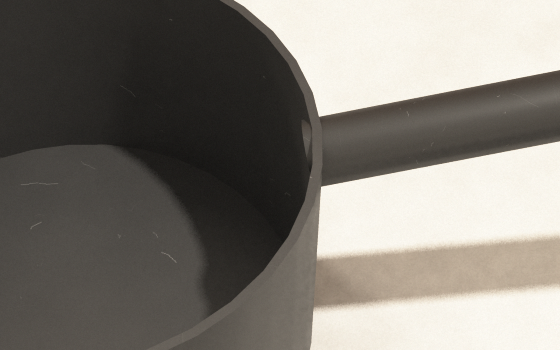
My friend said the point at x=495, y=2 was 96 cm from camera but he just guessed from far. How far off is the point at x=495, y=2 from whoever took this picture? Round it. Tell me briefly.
The range from the camera to the point at x=495, y=2 is 71 cm.
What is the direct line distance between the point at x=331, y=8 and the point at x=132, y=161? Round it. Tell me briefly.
Measured in 3D, the distance from the point at x=331, y=8 to the point at x=132, y=161 is 11 cm.
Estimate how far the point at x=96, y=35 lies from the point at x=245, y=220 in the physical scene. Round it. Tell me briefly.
As the crow flies, the point at x=245, y=220 to the point at x=96, y=35 is 9 cm.
